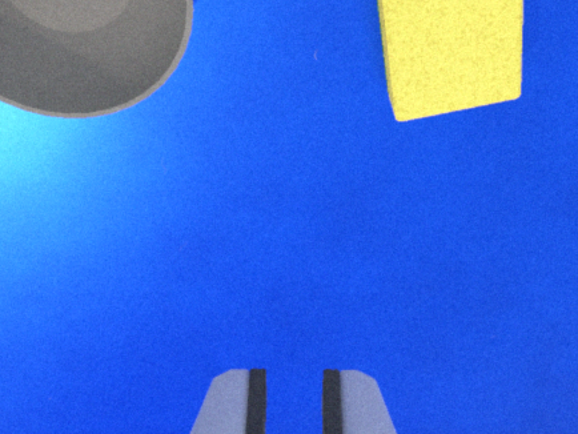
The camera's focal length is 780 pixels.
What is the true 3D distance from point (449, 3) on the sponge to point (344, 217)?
around 16.4 cm
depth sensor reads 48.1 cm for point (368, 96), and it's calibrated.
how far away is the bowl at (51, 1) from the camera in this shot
around 42.4 cm
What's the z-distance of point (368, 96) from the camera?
48.1 cm
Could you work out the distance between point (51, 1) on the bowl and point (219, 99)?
around 10.7 cm
